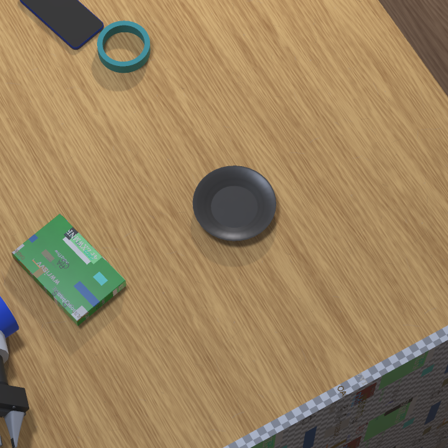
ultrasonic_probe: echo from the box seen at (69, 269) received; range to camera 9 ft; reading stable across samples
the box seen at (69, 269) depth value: 9 ft
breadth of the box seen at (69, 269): 0.4 ft
